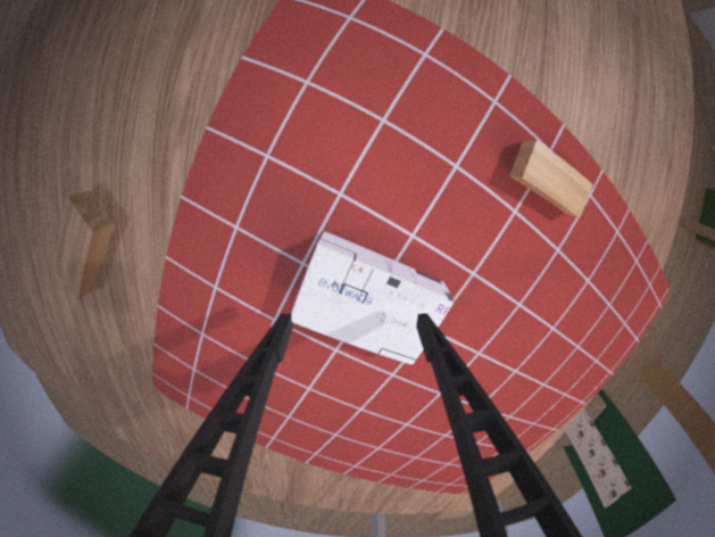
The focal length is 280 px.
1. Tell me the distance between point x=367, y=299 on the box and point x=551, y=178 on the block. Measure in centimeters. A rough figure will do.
About 13 cm
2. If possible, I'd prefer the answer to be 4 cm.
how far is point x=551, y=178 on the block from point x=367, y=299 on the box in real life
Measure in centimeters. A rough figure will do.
About 13 cm
